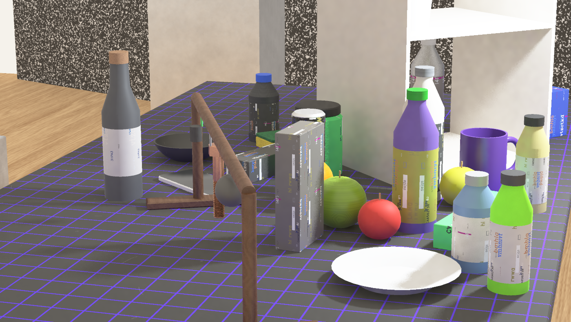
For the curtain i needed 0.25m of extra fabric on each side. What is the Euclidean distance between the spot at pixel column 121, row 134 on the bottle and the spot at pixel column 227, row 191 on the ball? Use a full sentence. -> Measured point to point, the spot at pixel column 121, row 134 on the bottle and the spot at pixel column 227, row 191 on the ball are 0.47m apart.
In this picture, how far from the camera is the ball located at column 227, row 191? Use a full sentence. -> Relative to the camera, the ball located at column 227, row 191 sits at a depth of 1.4m.
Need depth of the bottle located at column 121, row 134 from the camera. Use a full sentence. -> The depth at the bottle located at column 121, row 134 is 1.83m.
